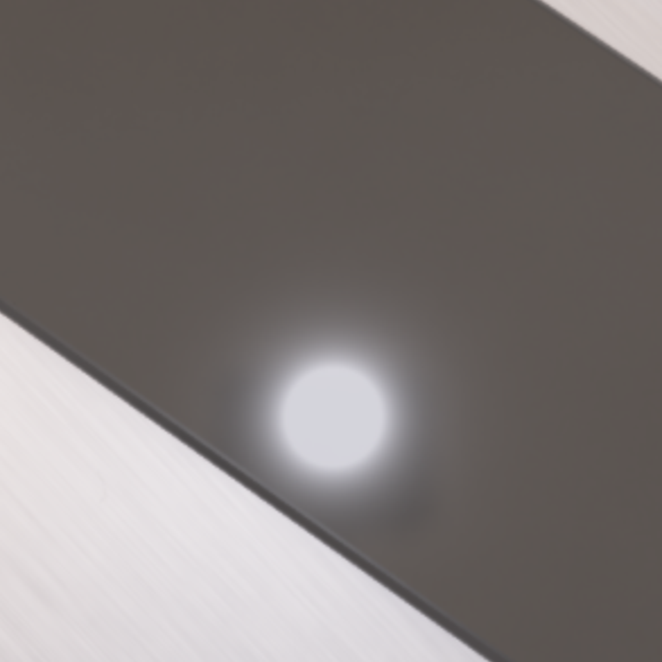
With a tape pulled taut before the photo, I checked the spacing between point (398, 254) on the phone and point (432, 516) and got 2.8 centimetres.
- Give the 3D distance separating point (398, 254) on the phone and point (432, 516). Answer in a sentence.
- The stated value is 2.8 centimetres.
